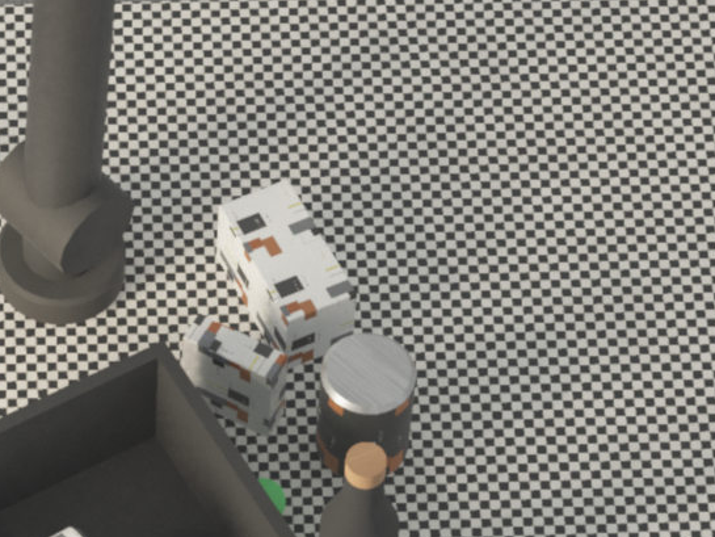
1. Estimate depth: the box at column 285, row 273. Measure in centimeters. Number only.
391
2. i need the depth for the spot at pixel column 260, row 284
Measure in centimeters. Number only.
392
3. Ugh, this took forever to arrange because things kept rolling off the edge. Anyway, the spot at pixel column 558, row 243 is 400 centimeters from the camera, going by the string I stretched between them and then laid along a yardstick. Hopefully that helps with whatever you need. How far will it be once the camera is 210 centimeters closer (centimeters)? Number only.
190
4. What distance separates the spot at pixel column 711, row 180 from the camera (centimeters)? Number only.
404
